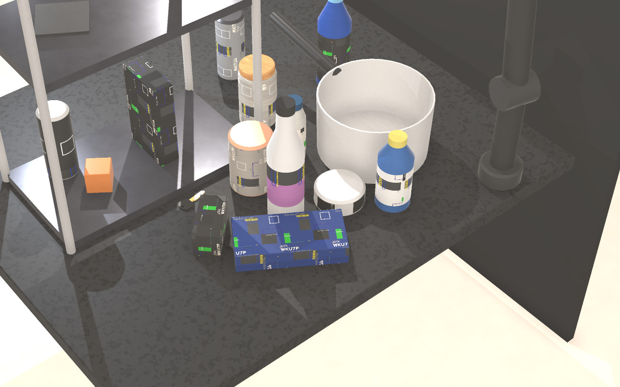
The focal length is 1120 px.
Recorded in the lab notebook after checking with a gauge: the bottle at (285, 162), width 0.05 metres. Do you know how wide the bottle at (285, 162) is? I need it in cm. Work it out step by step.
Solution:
Physical size ≈ 5.0 cm, as given
No estimate is needed, so the answer is 5.0 cm.
